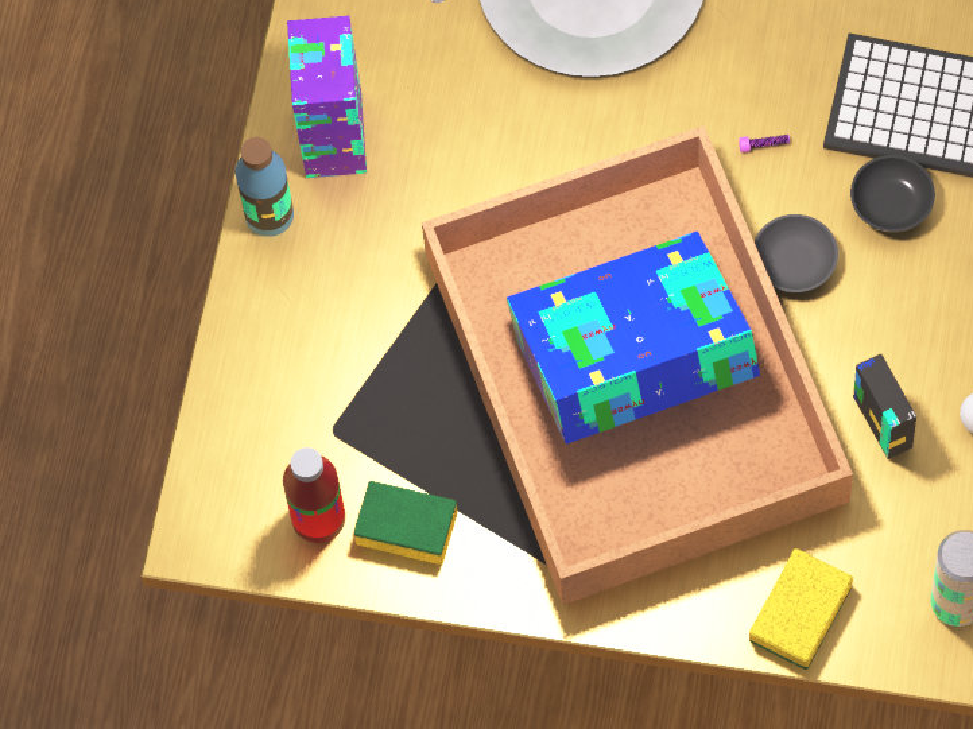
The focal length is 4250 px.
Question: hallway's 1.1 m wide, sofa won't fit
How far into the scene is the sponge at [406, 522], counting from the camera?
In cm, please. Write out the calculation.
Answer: Actual size ≈ 9.1 cm
Endpoints: (361, 512), (451, 533)
Size in pixels = √((451 - 361)² + (533 - 512)²) = 92 px
Depth = focal length × actual size / size in pixels = 4250 × 9.1 / 92 = 420.4 cm
